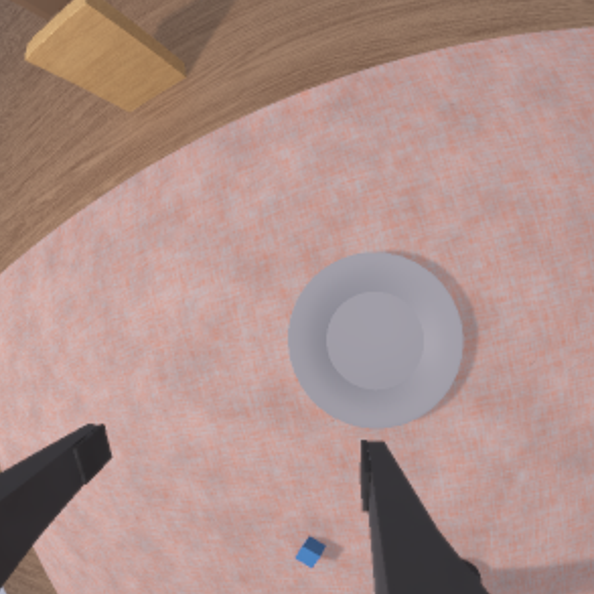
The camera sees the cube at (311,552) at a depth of 15 inches.
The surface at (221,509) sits 17.7 inches from the camera.
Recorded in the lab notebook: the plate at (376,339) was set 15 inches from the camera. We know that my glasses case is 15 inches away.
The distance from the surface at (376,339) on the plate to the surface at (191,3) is 78.4 inches.
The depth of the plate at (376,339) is 15 inches.
